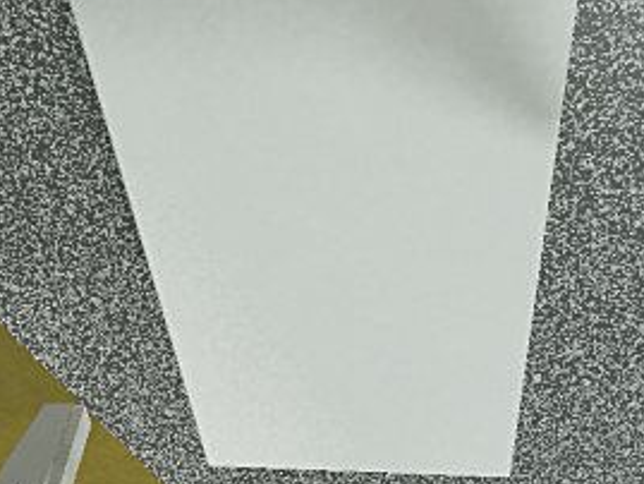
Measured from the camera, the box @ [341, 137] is 0.15 m away.
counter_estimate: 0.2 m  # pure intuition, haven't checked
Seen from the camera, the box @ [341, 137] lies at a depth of 0.15 m.
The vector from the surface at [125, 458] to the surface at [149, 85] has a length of 1.93 m.
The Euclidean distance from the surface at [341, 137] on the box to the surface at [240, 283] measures 0.05 m.
